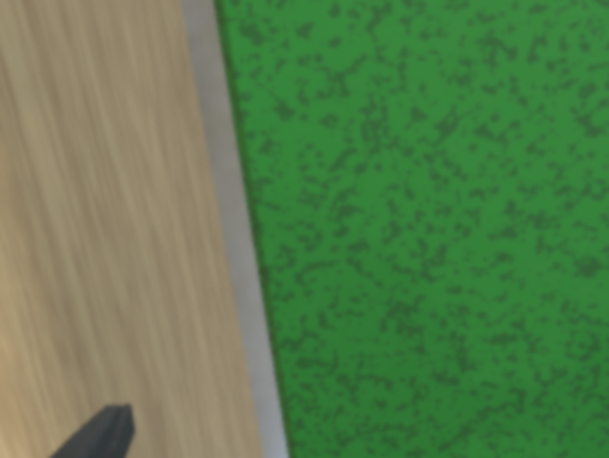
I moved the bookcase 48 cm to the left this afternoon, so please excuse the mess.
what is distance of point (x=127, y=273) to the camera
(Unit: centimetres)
around 73.8 cm
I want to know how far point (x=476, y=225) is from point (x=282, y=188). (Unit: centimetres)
around 3.2 cm
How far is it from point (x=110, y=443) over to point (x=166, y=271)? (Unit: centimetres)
around 72.4 cm
